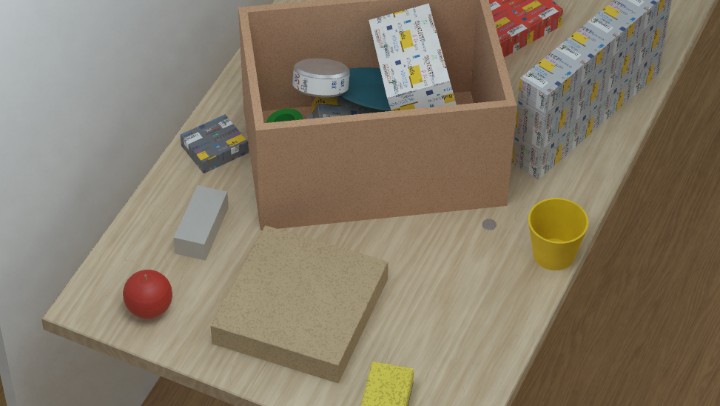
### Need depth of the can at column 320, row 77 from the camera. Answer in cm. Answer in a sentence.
Relative to the camera, the can at column 320, row 77 sits at a depth of 294 cm.

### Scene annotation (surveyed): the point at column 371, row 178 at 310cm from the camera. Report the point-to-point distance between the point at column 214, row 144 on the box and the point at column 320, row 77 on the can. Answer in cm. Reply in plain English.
Straight-line distance, the point at column 214, row 144 on the box to the point at column 320, row 77 on the can: 25 cm.

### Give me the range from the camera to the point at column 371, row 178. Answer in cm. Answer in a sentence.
Relative to the camera, the point at column 371, row 178 sits at a depth of 310 cm.

